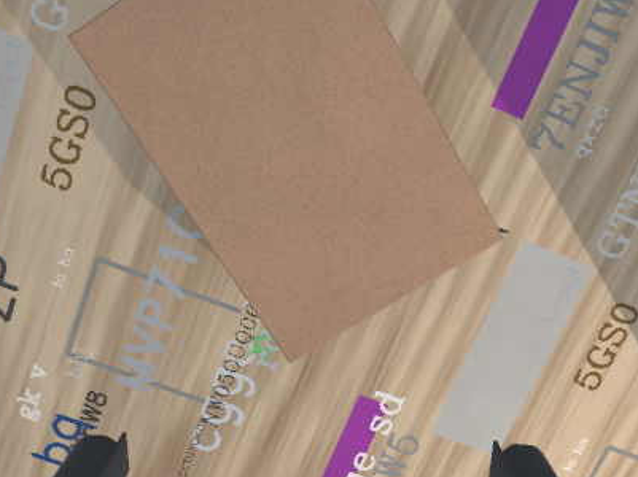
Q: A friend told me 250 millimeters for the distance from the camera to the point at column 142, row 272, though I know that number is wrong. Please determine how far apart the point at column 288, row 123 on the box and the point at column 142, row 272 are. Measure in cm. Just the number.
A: 11.7
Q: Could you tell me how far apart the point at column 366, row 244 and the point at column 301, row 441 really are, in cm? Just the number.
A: 13.4
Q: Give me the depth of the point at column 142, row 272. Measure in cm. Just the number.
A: 27.2
